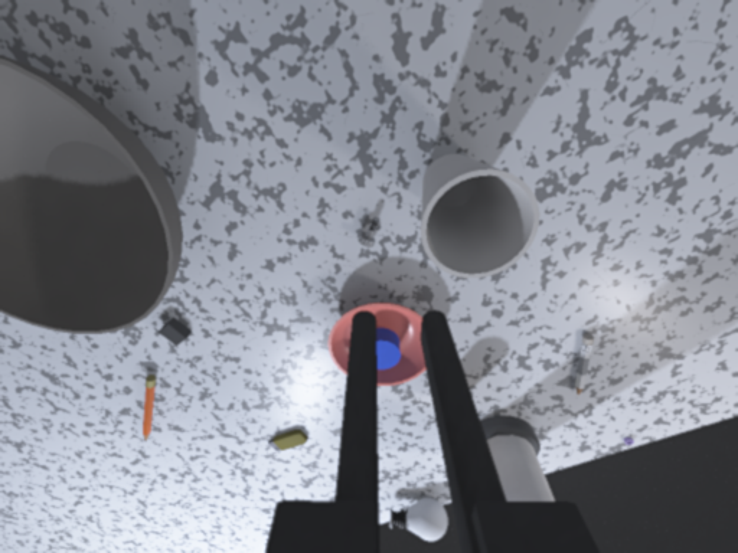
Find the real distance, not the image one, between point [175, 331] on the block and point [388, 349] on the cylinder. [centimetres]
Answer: 22.2 cm
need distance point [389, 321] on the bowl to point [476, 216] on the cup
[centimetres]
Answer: 14.1 cm
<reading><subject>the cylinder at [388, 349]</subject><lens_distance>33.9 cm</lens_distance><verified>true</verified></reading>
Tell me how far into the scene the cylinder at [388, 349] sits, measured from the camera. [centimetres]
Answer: 33.9 cm
